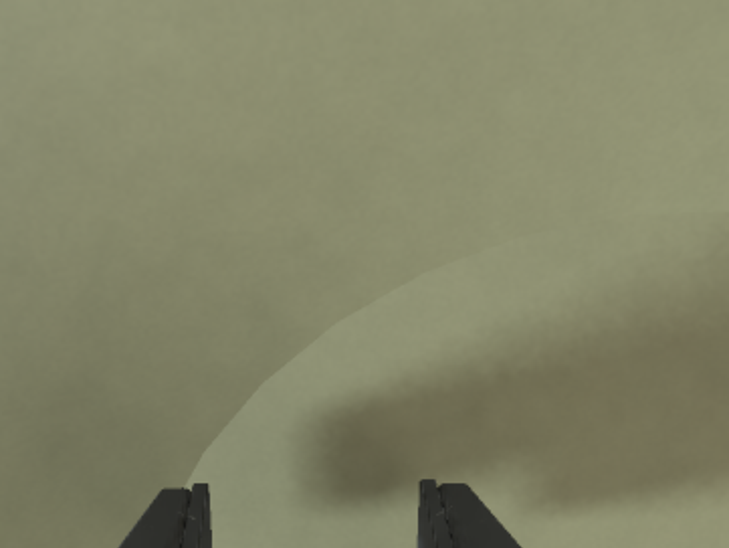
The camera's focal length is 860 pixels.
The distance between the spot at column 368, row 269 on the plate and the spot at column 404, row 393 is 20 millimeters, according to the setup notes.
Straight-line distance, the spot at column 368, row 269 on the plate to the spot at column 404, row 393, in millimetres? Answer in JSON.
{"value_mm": 20}
